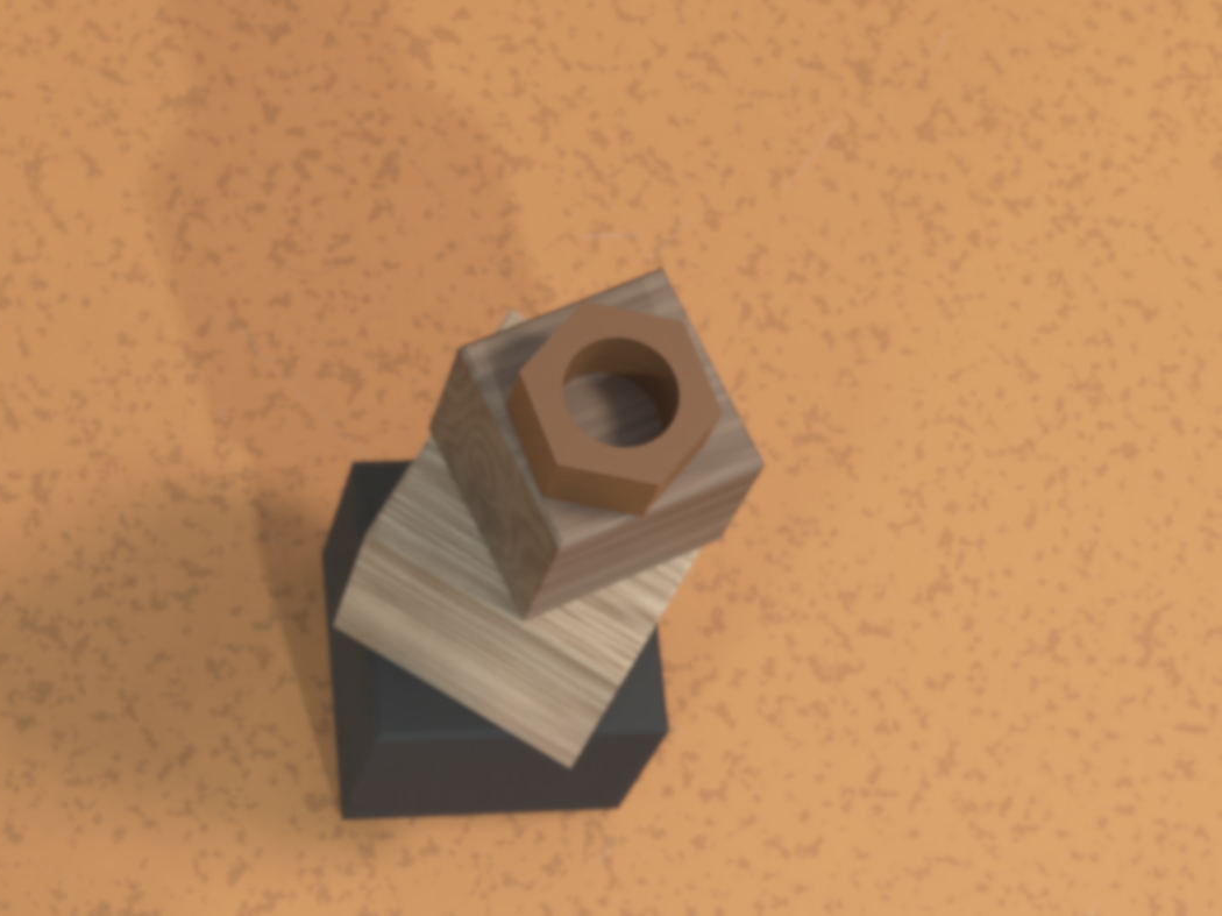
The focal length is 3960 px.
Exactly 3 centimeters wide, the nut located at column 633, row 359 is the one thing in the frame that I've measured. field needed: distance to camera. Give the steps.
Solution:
Physical size = 3.0 cm (as stated)
Opposite edges: (540, 491), (684, 324)
Size in the image = √((684 − 540)² + (491 − 324)²) = 221 px
Distance from the camera = focal length × physical size ÷ size in the image = 3960 × 3.0 ÷ 221 = 53.8 cm
